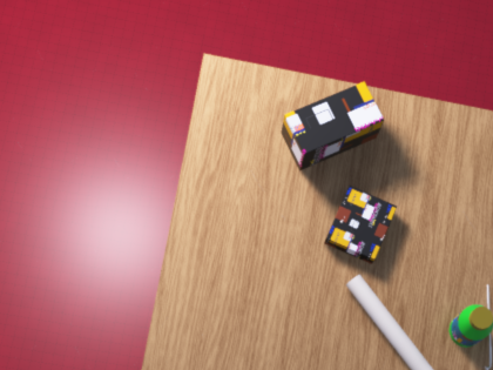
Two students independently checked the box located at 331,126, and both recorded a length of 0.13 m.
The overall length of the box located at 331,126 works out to 0.13 m.
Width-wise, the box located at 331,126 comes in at 0.08 m.
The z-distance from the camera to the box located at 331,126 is 1.58 m.
